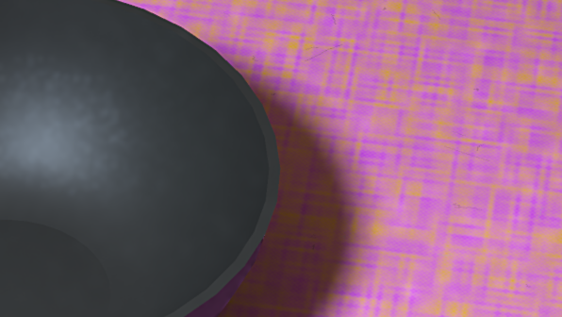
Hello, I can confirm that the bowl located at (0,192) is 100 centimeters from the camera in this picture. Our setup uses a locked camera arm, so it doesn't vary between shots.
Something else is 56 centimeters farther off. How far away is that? 156 centimeters
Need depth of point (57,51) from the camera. around 99.9 centimeters
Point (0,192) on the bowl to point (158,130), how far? around 4.8 centimeters
